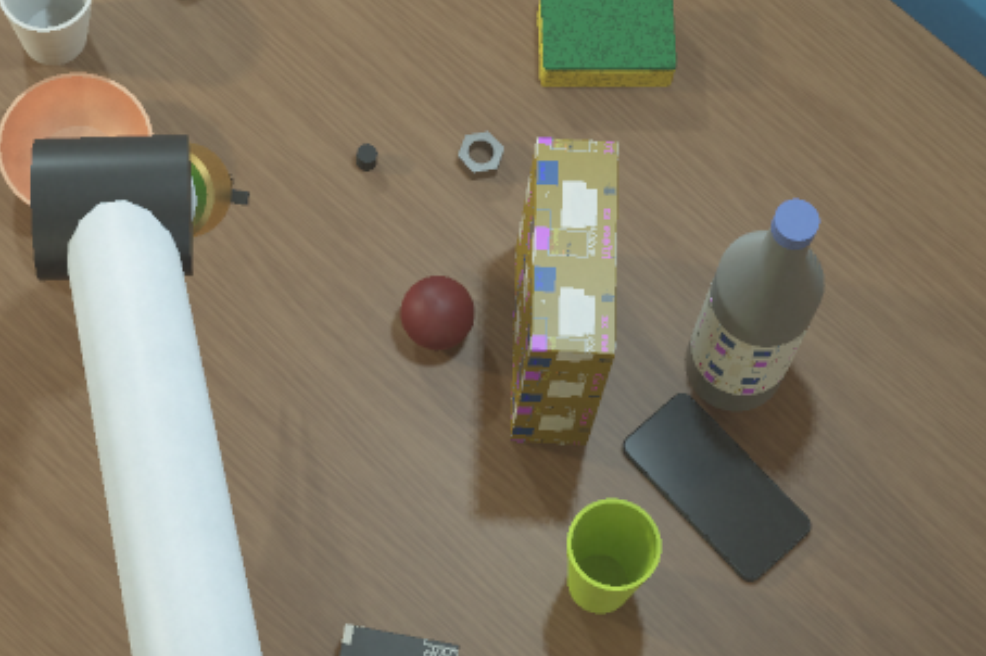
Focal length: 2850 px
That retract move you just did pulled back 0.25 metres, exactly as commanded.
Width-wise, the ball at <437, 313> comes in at 0.05 metres.
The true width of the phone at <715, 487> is 0.07 metres.
